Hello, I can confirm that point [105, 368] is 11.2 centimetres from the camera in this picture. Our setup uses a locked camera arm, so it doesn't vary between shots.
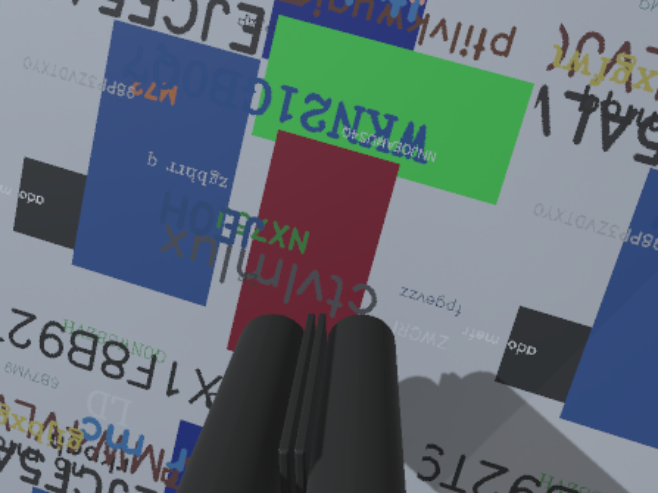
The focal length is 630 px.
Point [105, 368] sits 11.2 centimetres from the camera.
